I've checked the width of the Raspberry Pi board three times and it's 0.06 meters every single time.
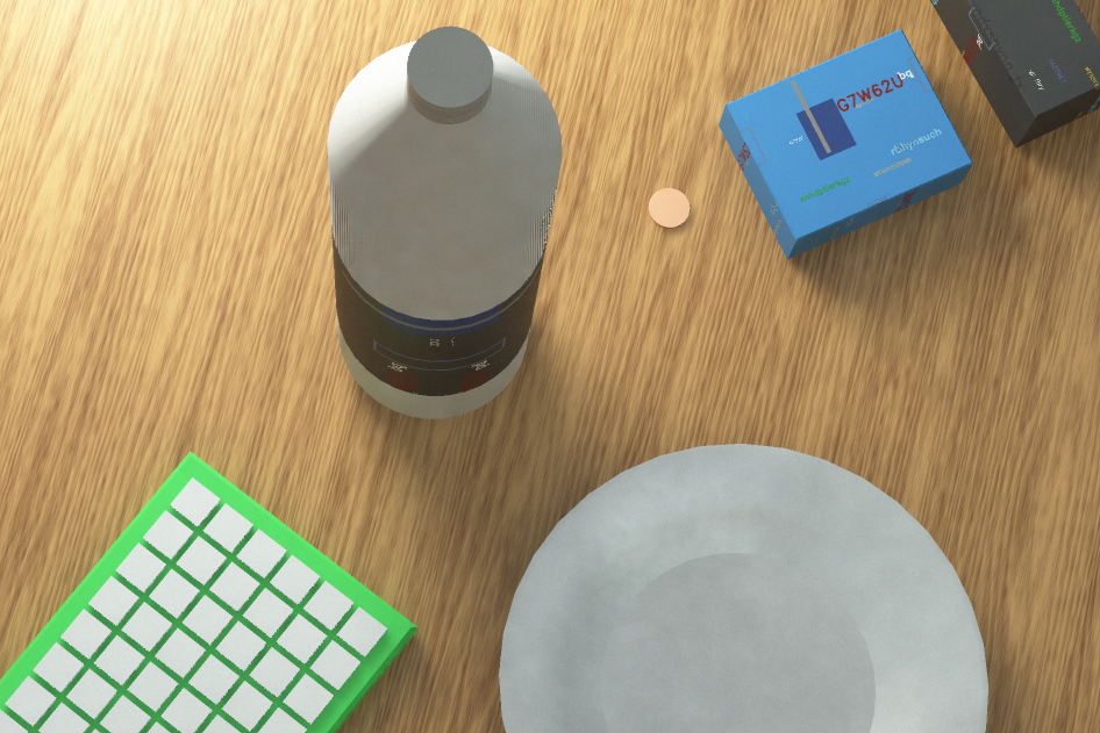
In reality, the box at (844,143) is 0.095 meters wide.
